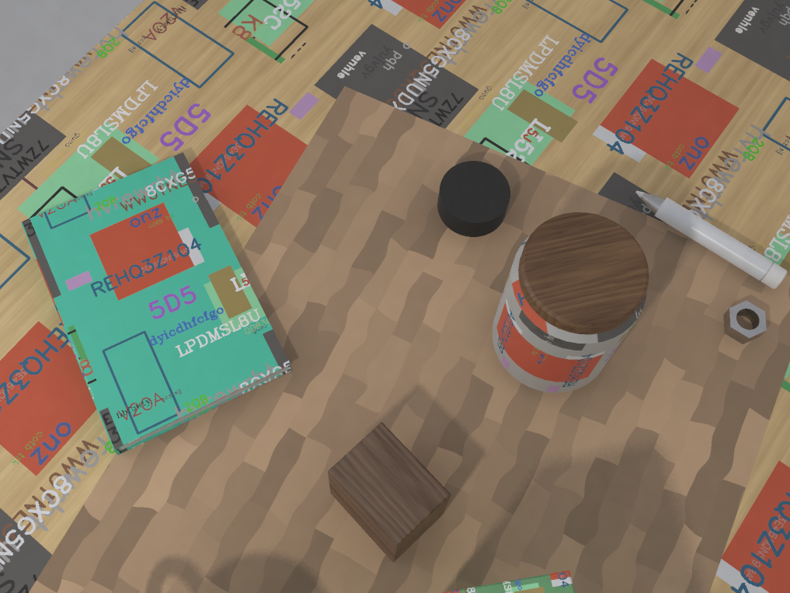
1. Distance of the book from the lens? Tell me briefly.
Roughly 73.5 centimeters.
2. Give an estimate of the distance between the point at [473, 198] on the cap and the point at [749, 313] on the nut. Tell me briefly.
21.9 centimeters or so.
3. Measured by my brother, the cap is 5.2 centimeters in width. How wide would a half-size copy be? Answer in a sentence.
That would be 2.6 centimeters.
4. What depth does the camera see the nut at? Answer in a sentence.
The camera is 72.5 centimeters from the nut.
